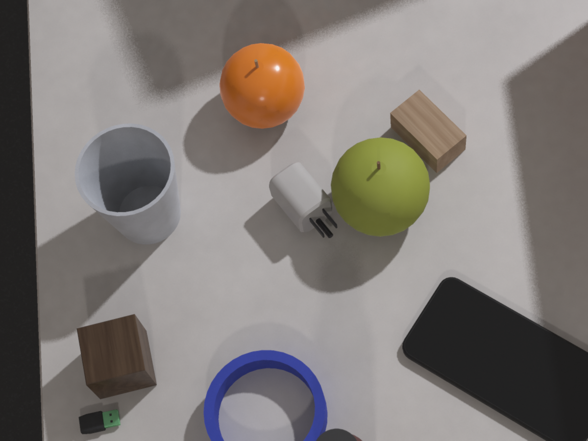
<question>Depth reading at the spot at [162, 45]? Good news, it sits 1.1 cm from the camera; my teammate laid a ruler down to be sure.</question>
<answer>1.1 cm can't be right. It looks like about 1.08 metres.</answer>
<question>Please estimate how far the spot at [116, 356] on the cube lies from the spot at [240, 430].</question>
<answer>approx. 0.11 metres</answer>
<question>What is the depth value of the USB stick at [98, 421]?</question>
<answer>approx. 0.95 metres</answer>
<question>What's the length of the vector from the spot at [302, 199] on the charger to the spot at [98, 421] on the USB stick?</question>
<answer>approx. 0.23 metres</answer>
